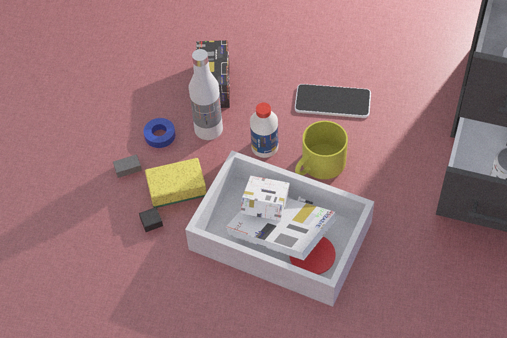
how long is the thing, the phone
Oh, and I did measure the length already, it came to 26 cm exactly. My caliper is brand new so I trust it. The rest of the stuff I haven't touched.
26 cm.
